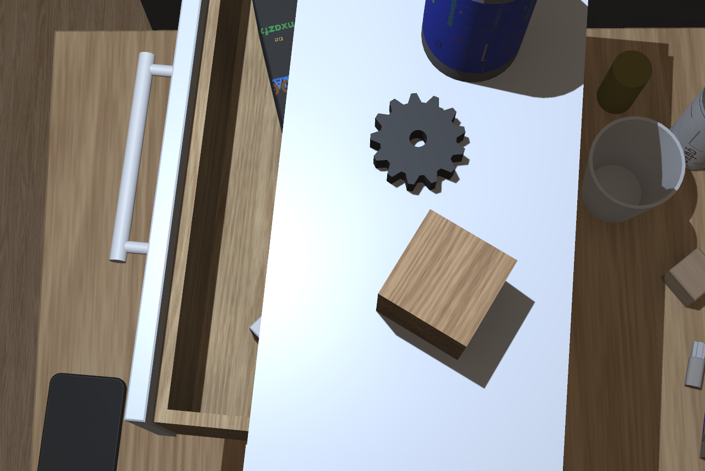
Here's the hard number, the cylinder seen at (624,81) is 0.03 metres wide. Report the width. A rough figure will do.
0.03 metres
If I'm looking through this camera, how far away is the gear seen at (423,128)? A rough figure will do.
About 0.58 metres
